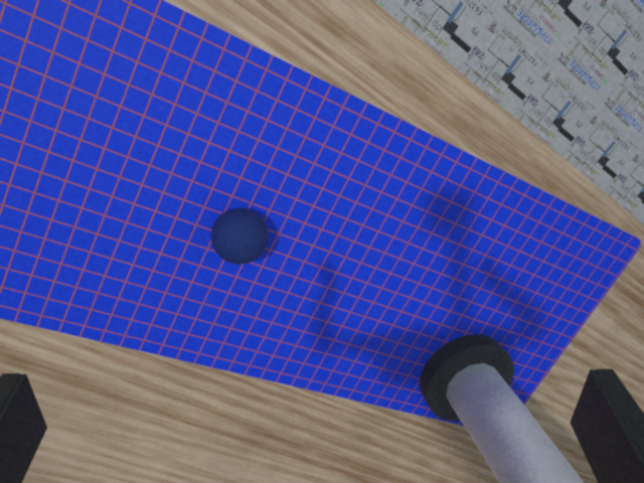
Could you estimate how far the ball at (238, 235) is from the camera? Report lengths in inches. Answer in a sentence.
It's roughly 15 inches from the lens.
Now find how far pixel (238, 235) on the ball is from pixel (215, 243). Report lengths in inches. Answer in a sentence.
They're about 0.7 inches apart.
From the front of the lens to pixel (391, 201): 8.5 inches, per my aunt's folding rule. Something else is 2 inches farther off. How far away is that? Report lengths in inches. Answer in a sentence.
It works out to 10.5 inches.
